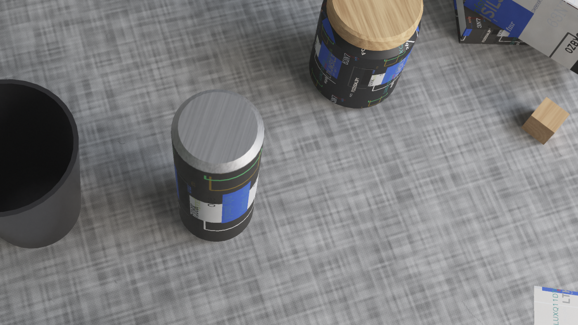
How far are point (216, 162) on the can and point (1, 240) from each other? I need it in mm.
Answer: 199 millimetres.
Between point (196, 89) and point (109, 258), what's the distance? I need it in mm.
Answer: 146 millimetres.
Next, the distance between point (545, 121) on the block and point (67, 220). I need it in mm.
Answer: 355 millimetres.
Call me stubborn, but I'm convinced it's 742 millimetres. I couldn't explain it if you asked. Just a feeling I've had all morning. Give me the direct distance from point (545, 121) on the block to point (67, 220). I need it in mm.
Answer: 355 millimetres.
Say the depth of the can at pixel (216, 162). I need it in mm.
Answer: 440 millimetres.
